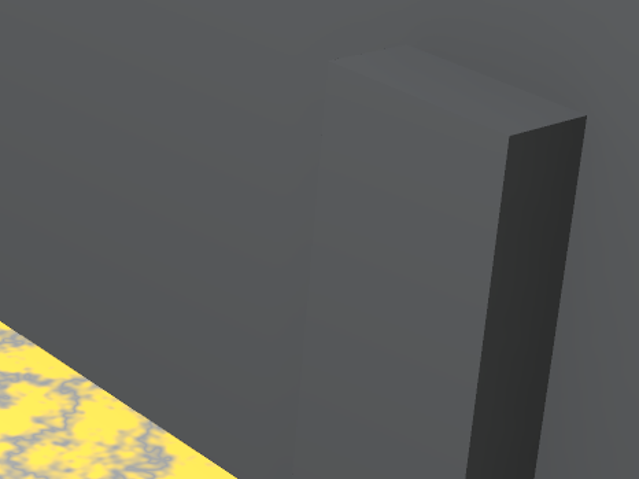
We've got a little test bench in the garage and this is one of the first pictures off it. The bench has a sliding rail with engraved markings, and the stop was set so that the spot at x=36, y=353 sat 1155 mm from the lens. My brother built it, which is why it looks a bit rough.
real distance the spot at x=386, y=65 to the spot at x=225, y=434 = 193 mm.
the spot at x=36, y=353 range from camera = 1155 mm.
